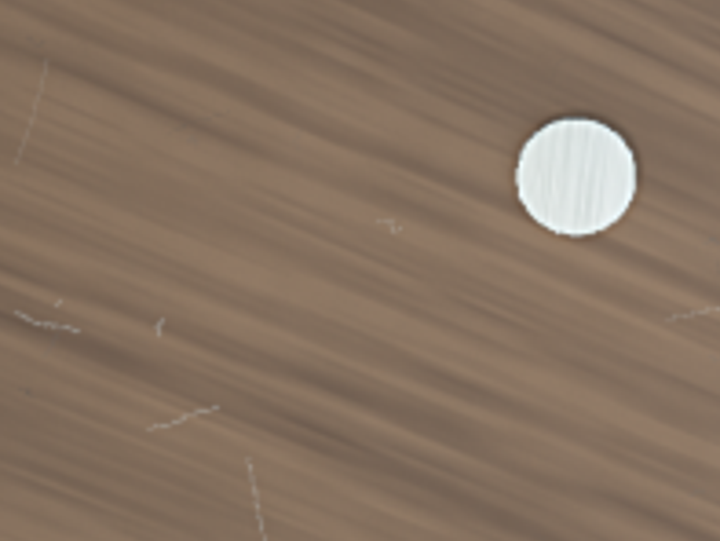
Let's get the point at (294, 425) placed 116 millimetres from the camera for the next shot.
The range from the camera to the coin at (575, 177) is 335 millimetres.
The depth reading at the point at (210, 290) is 355 millimetres.
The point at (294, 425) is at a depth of 361 millimetres.
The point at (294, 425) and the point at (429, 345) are 34 millimetres apart.
